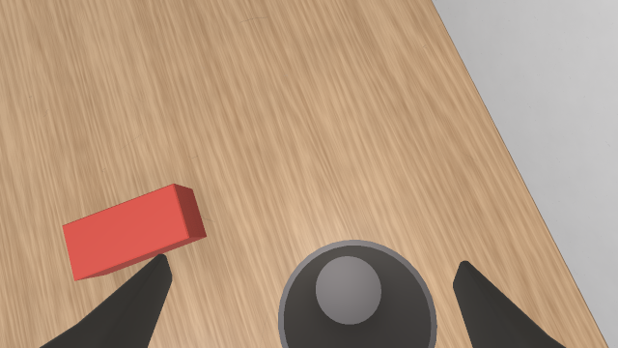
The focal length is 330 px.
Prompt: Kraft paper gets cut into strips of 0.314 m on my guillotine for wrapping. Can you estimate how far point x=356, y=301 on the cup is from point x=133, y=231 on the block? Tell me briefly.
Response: About 0.177 m.

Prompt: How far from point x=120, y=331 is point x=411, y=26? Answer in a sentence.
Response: It comes to 0.306 m.

